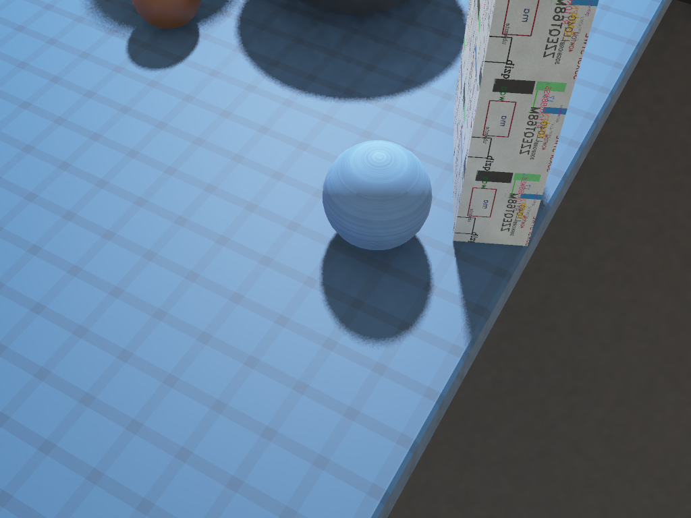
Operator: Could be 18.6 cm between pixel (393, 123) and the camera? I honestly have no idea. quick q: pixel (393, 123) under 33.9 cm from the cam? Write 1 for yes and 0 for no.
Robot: 0
